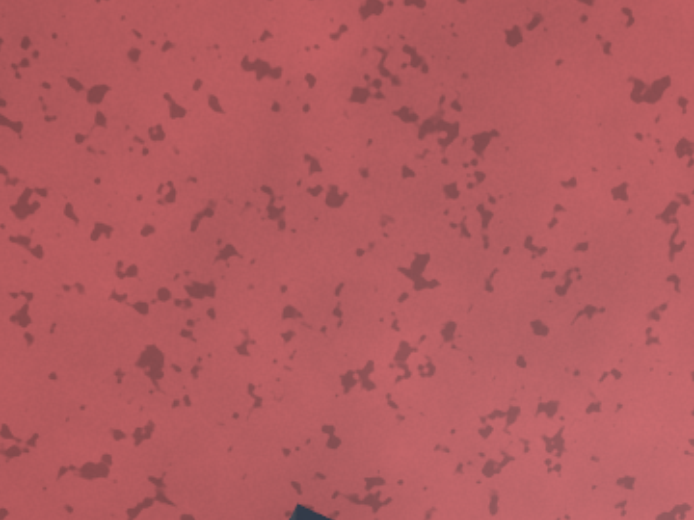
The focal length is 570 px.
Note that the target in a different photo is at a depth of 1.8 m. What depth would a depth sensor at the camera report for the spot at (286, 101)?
0.118 m
